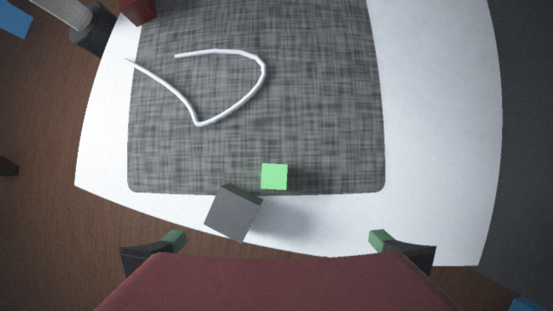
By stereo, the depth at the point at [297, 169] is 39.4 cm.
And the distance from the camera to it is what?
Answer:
39.4 cm
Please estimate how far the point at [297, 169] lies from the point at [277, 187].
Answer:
Approx. 5.6 cm
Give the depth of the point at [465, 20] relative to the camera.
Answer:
Approx. 39.7 cm
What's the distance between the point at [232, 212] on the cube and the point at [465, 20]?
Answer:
Approx. 67.5 cm
